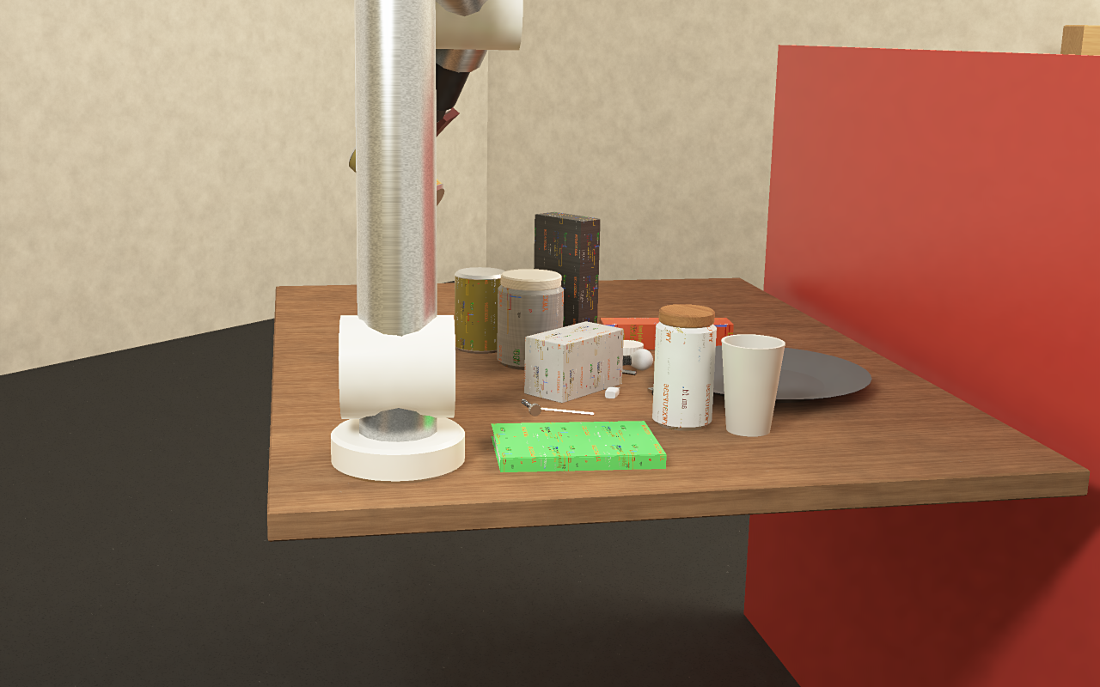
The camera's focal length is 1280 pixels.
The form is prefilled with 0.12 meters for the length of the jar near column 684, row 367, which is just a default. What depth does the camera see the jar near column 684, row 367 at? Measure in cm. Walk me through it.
Physical size ≈ 14.2 cm
Edge pixels: (681, 430), (687, 304)
Size in the image = √((687 - 681)² + (430 - 304)²) = 126 px
Distance from the camera = focal length × physical size / size in the image = 1280 × 14.2 / 126 = 144.3 cm
